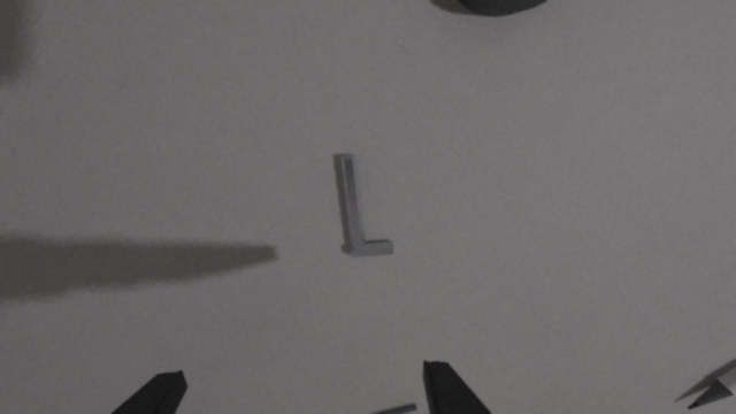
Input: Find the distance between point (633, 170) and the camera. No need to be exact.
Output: about 15 cm
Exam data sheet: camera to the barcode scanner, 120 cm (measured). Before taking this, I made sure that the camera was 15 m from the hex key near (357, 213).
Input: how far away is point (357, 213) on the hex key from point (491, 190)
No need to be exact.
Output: about 6 cm
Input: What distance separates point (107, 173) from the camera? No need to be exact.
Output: about 15 cm
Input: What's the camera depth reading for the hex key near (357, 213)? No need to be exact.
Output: 15 m can't be right. It looks like about 15 cm.
